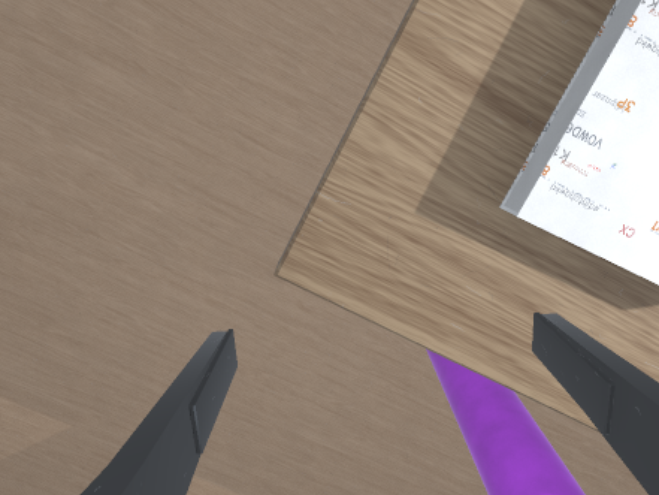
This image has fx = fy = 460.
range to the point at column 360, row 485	1.312 meters.
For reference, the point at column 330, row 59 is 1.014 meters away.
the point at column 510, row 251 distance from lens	0.267 meters.
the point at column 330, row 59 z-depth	1.014 meters.
